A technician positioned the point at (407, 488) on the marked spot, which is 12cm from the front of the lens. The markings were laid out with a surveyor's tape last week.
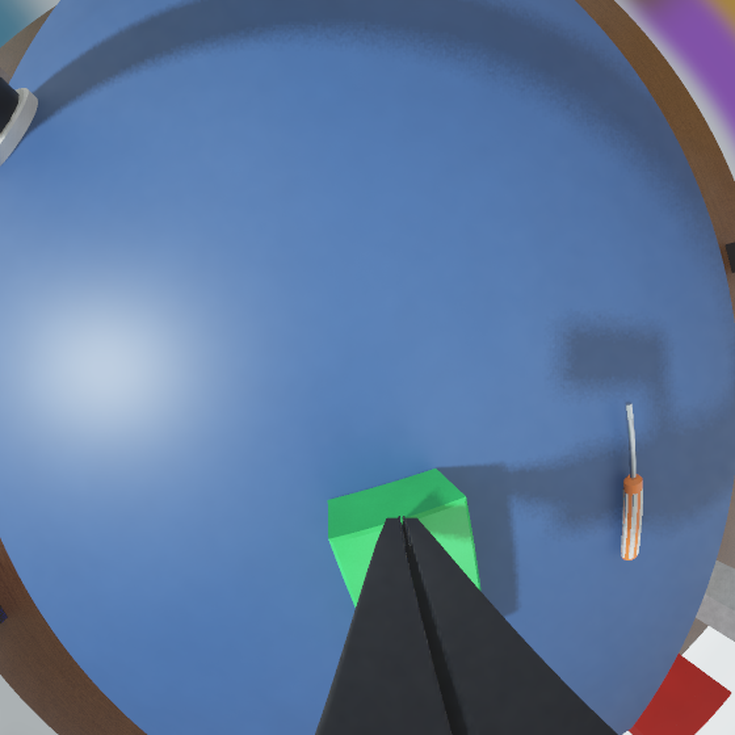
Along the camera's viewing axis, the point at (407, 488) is 12cm out.
